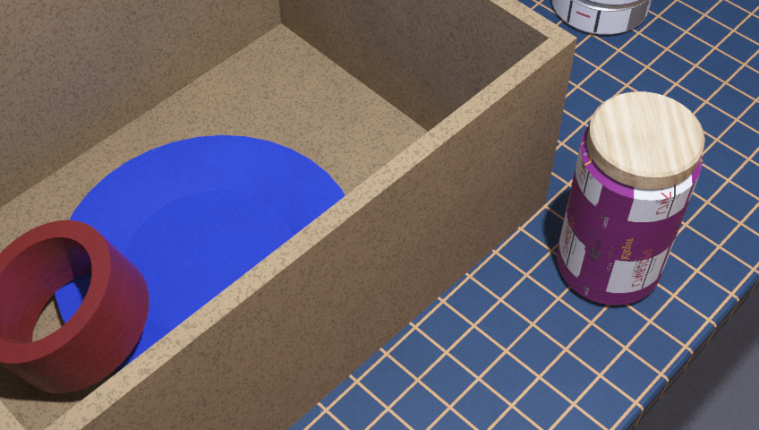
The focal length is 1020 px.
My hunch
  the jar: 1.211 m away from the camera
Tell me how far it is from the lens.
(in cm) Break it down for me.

Physical size ≈ 7.3 cm
Edge pixels: (573, 177), (682, 218)
Size in pixels = √((682 - 573)² + (218 - 177)²) = 116 px
Depth = focal length · physical size / size in pixels = 1020 · 7.3 / 116 = 64.2 cm
